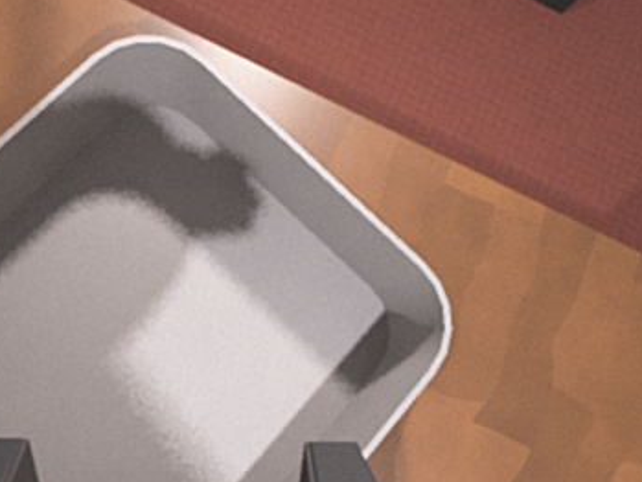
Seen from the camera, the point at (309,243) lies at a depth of 13.5in.
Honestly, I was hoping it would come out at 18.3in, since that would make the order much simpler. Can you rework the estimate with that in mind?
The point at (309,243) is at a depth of 13.5in.
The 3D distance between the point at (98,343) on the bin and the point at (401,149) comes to 8.8in.
